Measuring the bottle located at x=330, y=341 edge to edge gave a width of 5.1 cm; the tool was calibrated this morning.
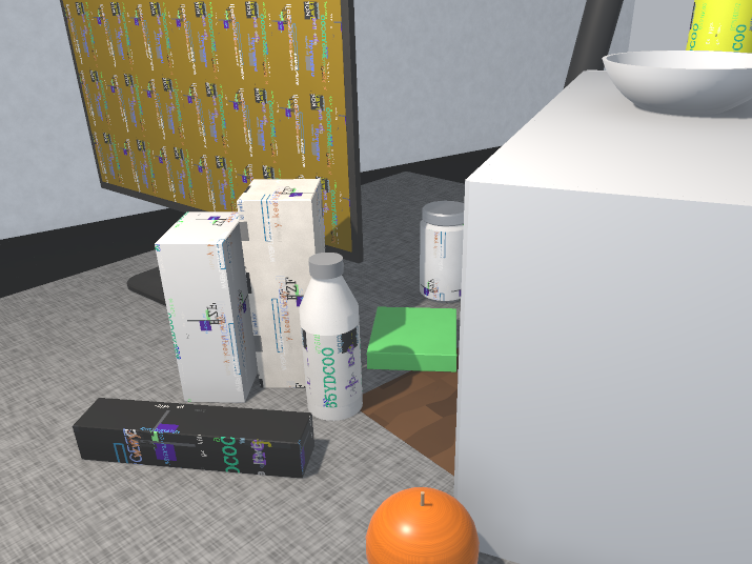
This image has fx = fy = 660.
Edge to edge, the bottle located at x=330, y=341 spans 5.1 cm.
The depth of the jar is 80.2 cm.
